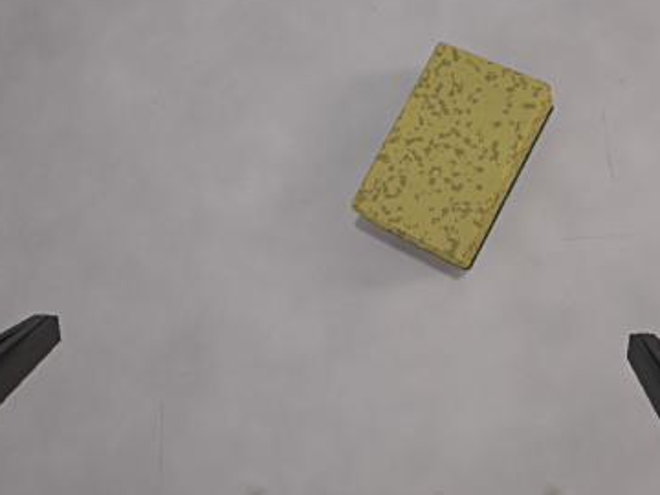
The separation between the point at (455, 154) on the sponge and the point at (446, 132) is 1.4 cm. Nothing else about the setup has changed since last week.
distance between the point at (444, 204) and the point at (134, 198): 21.9 cm.
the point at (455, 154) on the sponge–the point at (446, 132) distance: 1.4 cm.
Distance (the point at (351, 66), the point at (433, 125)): 9 cm.
